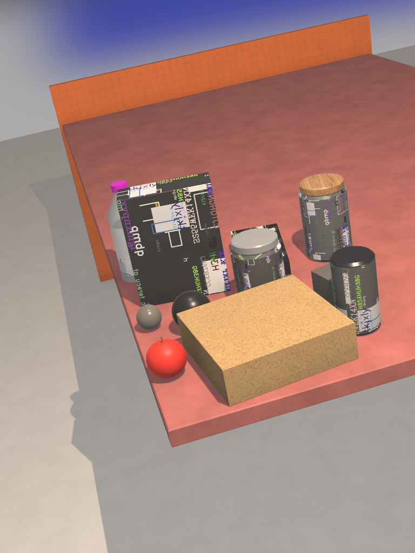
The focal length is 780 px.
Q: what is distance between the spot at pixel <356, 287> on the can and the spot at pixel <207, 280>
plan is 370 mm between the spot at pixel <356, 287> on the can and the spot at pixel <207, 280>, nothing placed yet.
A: 320 mm
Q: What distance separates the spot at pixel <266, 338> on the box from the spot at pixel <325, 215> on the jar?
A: 359 mm
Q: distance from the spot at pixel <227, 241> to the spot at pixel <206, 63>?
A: 1437 mm
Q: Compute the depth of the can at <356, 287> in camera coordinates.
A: 1127 mm
